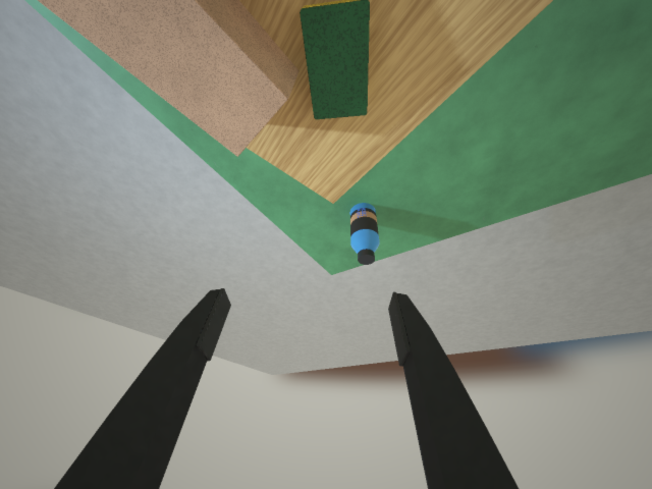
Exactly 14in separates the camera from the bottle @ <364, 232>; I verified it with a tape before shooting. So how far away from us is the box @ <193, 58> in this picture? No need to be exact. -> 8in
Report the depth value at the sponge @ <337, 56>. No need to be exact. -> 9in
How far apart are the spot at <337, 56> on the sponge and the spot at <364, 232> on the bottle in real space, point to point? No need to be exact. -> 8in
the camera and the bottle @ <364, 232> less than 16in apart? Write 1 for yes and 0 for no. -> 1
